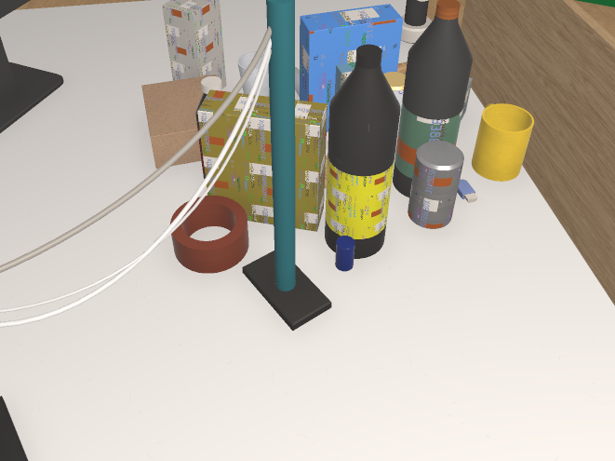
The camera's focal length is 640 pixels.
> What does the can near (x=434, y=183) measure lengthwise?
~0.132 meters.
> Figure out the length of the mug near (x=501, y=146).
~0.125 meters.
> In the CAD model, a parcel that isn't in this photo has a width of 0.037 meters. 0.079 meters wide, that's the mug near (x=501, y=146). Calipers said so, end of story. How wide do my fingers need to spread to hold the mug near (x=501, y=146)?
0.079 meters.
